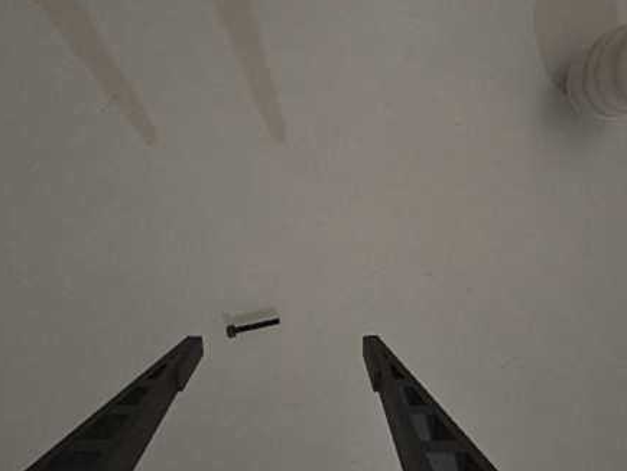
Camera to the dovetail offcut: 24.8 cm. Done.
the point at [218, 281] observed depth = 18 cm.
